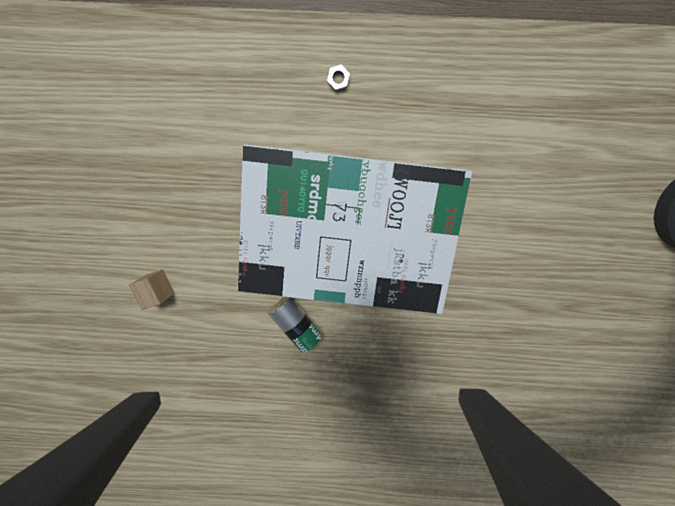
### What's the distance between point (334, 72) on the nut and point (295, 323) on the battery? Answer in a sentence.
A string stretched from point (334, 72) on the nut to point (295, 323) on the battery would measure 263 mm.

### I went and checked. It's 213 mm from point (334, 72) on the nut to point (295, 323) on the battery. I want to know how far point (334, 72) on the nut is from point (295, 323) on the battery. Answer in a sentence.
A straight line from point (334, 72) on the nut to point (295, 323) on the battery would be 213 mm long.

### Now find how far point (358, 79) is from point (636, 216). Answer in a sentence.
Point (636, 216) and point (358, 79) are 270 mm apart.

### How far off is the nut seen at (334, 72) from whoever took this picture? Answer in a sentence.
The camera is separated from the nut seen at (334, 72) by 273 mm.

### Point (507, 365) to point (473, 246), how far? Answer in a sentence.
Measured point to point, point (507, 365) and point (473, 246) are 132 mm apart.

